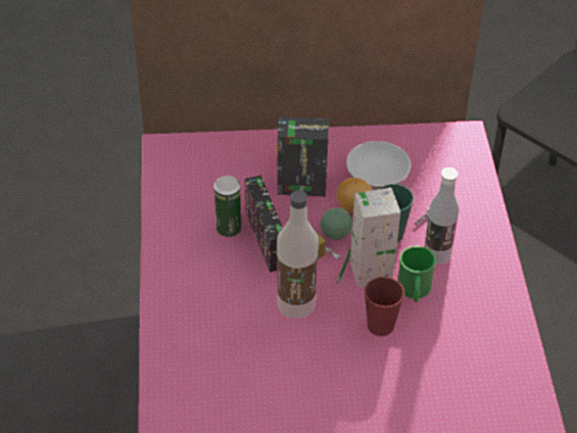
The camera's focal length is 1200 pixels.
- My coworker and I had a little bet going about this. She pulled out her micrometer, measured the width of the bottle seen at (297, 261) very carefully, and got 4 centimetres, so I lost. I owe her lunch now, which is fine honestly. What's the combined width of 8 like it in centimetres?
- 32 centimetres
